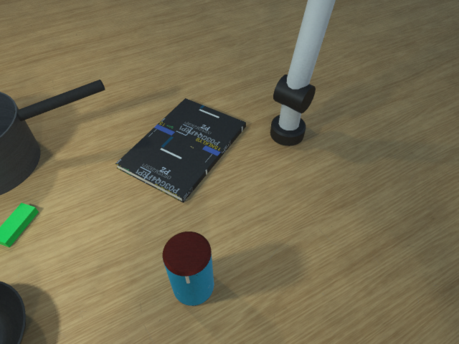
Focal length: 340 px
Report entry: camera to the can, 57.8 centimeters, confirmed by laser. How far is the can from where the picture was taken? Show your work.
Depth = 57.8 cm (given)
There's nothing to calculate: the depth is 57.8 cm.
